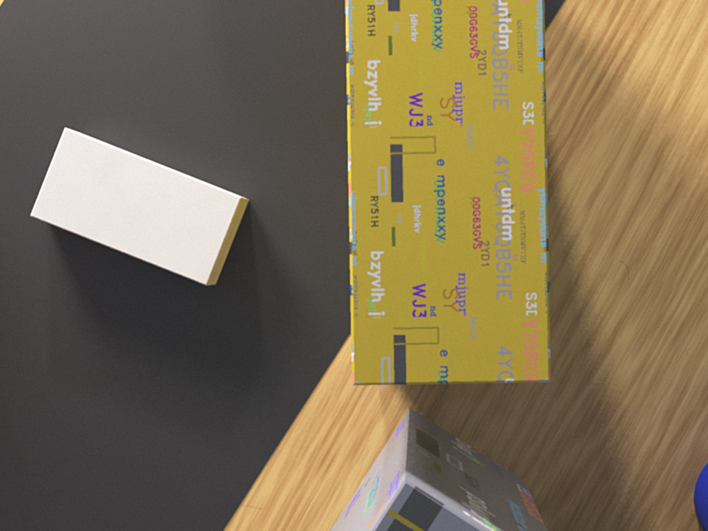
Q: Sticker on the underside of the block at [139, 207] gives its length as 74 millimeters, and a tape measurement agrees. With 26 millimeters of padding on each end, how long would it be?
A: That comes to 126 millimeters.
